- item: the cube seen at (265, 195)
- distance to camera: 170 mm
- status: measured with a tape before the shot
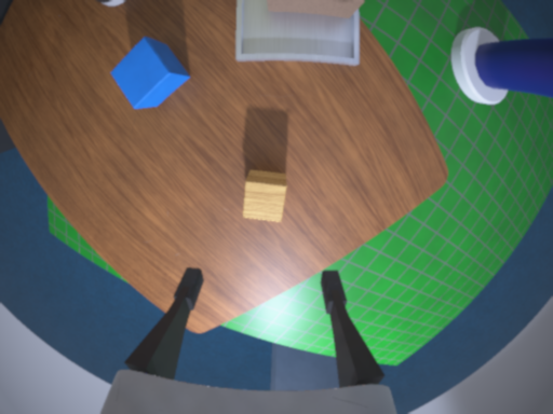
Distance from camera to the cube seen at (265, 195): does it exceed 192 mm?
no
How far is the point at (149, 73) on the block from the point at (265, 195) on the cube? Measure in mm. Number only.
118
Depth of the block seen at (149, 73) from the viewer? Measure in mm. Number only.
126
